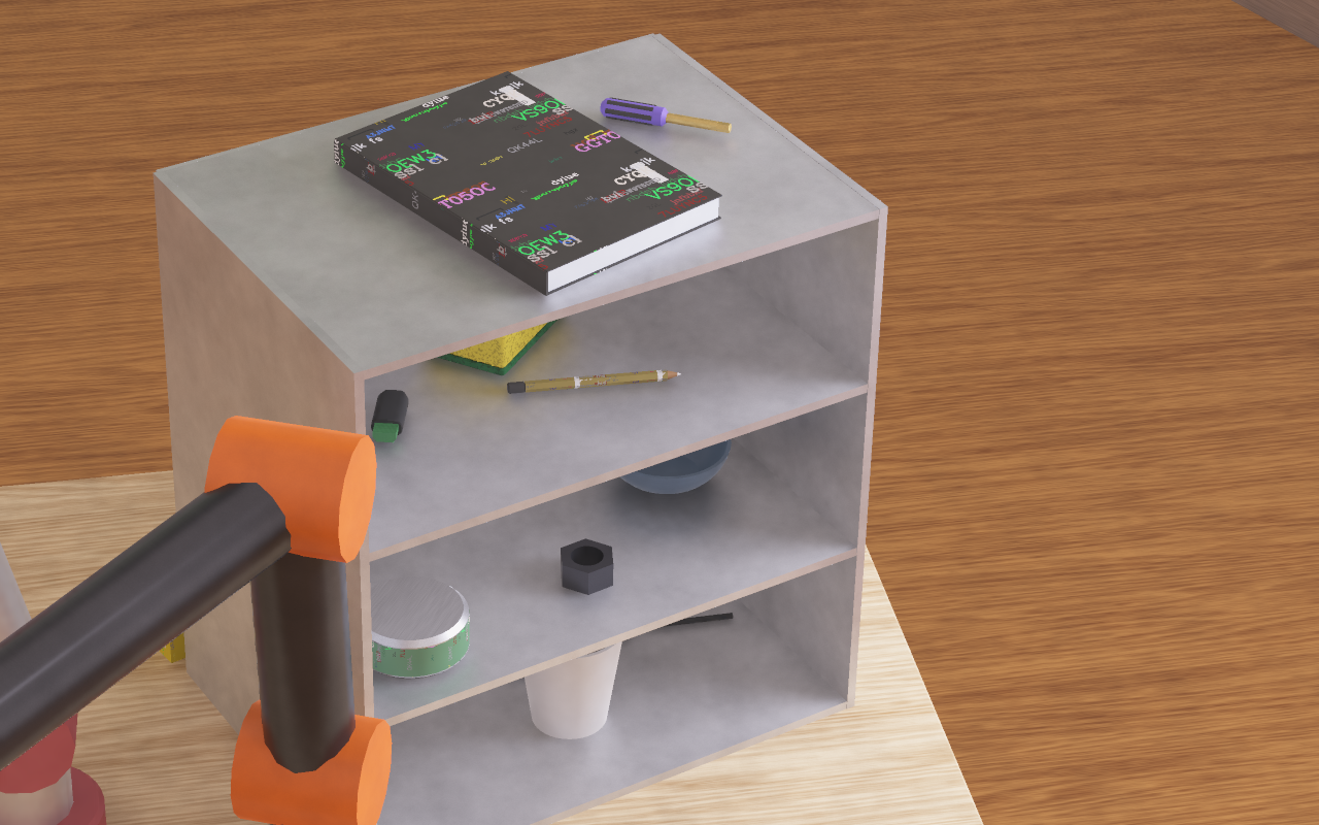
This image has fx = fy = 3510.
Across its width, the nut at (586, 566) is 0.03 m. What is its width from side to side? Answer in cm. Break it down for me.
Real size = 3.0 cm (as stated)
Answer: 3.0 cm
